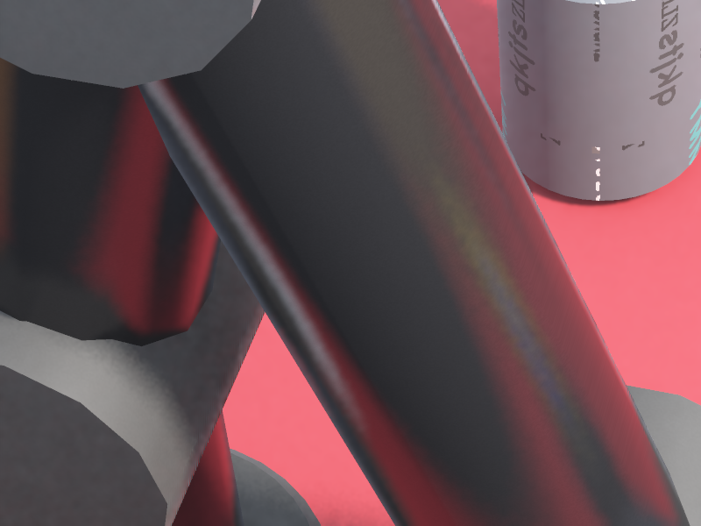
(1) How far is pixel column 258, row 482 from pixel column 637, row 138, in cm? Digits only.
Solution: 19.8
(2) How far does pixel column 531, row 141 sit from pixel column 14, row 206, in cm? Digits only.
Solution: 34.7
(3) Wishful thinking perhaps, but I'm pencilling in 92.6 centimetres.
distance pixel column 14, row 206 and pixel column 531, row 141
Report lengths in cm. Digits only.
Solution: 34.7
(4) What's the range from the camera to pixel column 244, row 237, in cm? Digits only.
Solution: 56.7
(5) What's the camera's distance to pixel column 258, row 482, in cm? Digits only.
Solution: 79.3
